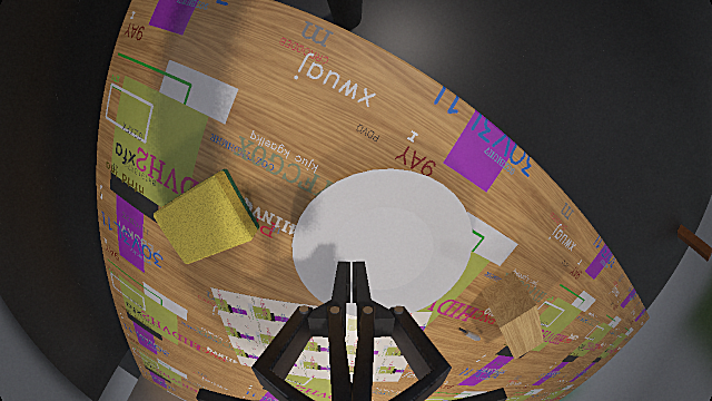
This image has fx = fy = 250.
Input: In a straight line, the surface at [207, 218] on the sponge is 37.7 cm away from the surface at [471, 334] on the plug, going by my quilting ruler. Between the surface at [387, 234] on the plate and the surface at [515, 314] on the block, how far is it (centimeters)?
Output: ~17.9 cm
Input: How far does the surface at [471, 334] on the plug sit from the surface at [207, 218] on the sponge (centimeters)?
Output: 37.7 cm
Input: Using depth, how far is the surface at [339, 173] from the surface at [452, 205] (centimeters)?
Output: ~10.8 cm
